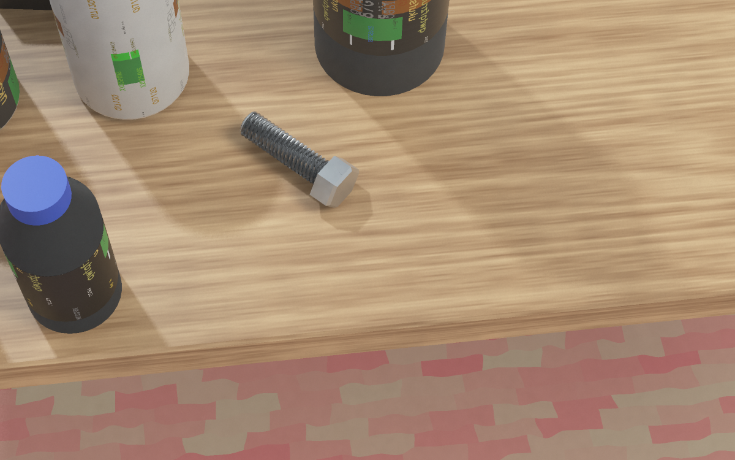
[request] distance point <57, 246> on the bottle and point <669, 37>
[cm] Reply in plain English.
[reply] Estimated: 38.3 cm.
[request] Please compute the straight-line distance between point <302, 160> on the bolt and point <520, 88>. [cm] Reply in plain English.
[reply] 13.8 cm
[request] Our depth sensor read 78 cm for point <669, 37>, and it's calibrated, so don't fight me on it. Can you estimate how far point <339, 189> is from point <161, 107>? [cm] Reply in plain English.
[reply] 10.6 cm
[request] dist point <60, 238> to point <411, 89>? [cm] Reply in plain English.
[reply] Straight line: 22 cm.
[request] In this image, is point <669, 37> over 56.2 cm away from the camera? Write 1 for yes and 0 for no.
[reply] 1
